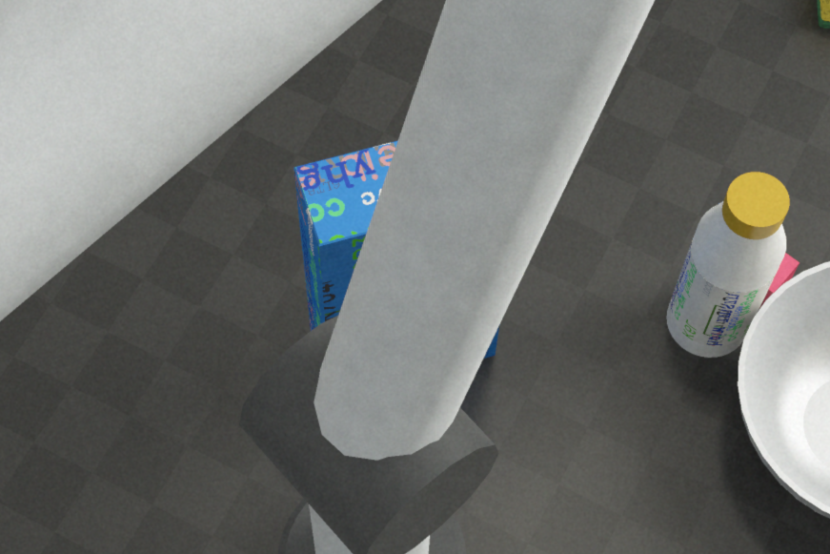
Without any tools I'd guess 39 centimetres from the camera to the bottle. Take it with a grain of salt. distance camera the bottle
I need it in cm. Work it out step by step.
Actual size ≈ 4.4 cm
Endpoints: (691, 245), (771, 282)
Apparent size = √((771 − 691)² + (282 − 245)²) = 88 px
Focal length ≈ 1640 px
Depth = focal length × actual size / apparent size = 1640 × 4.4 / 88 = 82.0 cm
